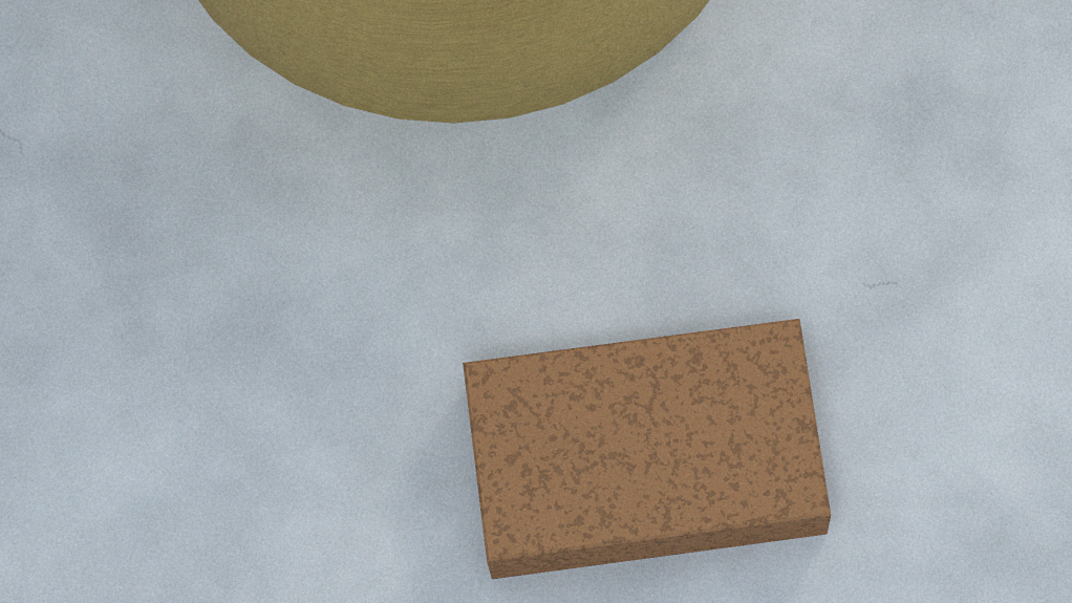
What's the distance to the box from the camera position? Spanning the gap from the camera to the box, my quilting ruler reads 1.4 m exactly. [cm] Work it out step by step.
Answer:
Distance ≈ 140.0 cm (from the question)
There's nothing to calculate: the depth is 140.0 cm.
